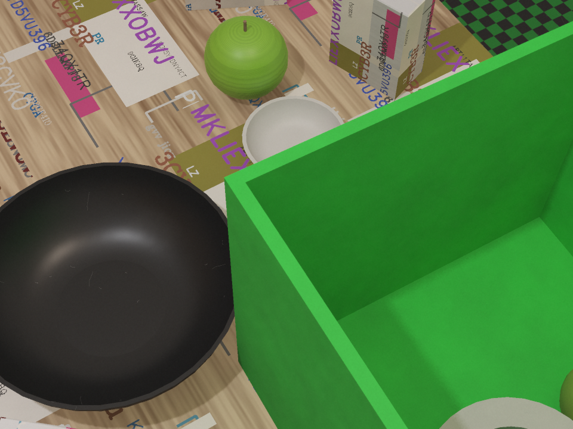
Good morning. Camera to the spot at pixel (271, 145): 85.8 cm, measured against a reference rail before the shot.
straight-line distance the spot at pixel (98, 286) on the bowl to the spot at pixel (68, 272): 2.9 cm
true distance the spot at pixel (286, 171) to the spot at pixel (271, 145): 31 cm
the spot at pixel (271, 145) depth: 85.8 cm
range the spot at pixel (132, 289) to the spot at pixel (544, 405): 33.1 cm
